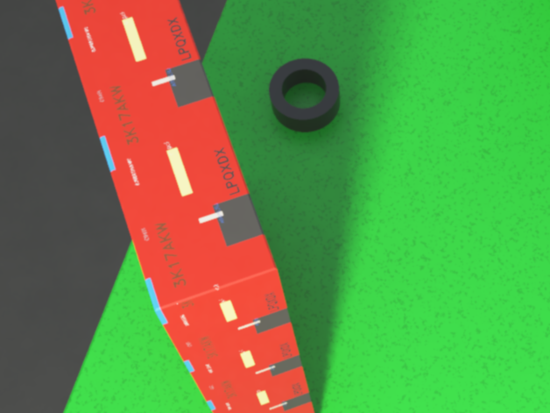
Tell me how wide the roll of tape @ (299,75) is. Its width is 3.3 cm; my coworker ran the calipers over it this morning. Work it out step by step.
True size = 3.3 cm, as given
No estimate is needed, so the answer is 3.3 cm.
